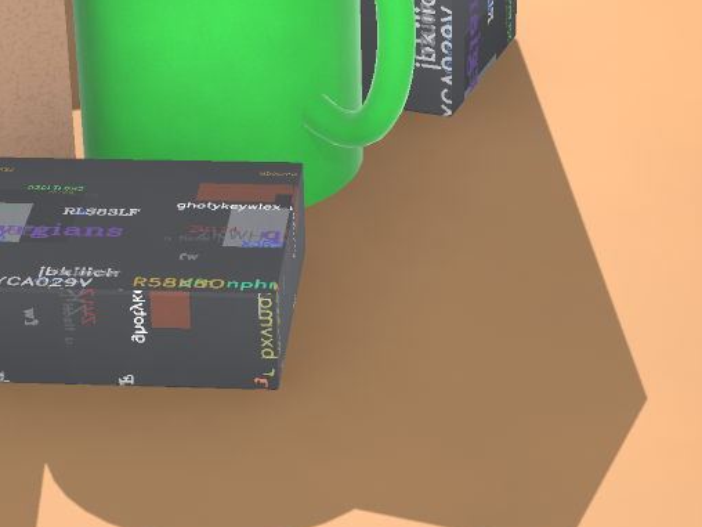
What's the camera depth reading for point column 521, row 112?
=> 80.9 centimeters
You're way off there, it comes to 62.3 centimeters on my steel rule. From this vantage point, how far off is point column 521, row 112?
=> 62.3 centimeters
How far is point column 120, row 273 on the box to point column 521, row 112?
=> 13.8 centimeters
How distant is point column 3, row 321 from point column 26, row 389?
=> 1.4 centimeters
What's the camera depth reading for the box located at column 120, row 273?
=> 51.8 centimeters
